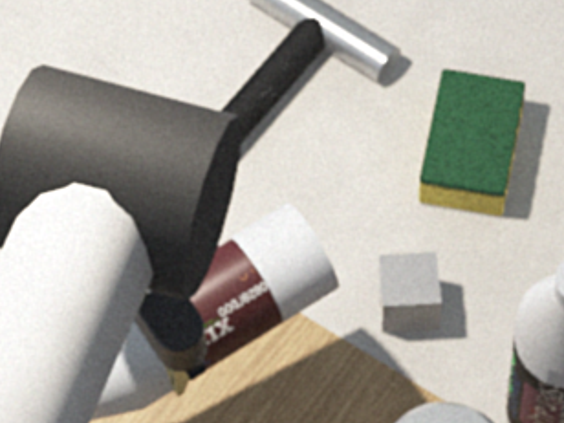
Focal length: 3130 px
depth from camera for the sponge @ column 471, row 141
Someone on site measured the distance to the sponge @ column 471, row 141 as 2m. 2m
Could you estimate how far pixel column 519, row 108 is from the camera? 2.01m
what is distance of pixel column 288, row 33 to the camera 2.06m
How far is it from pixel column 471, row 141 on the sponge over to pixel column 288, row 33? 0.15m
